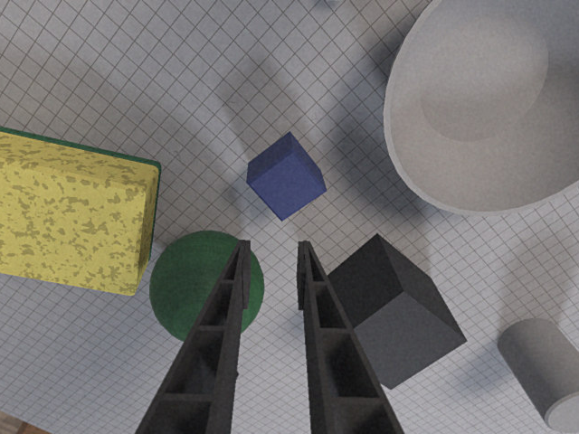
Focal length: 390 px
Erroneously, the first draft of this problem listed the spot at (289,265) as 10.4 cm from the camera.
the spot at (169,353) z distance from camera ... 30.3 cm
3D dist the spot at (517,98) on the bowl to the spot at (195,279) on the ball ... 19.4 cm
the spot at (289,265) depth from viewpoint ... 26.6 cm
